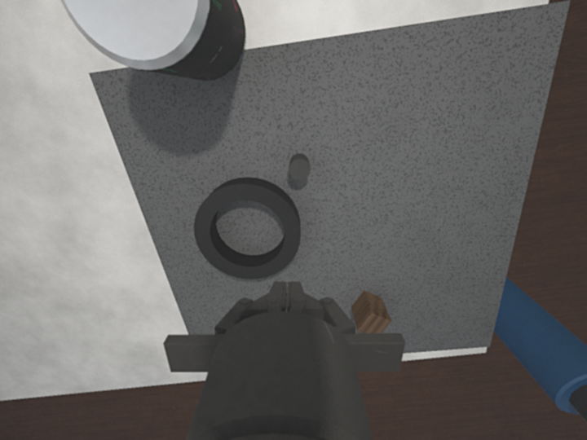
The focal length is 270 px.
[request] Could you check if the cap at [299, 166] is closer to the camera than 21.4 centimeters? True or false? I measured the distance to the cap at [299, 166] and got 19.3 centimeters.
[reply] True.
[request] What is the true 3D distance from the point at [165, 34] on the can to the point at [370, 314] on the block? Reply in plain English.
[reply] It comes to 23.2 centimeters.
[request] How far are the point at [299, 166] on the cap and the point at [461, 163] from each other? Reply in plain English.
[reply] Straight line: 12.8 centimeters.
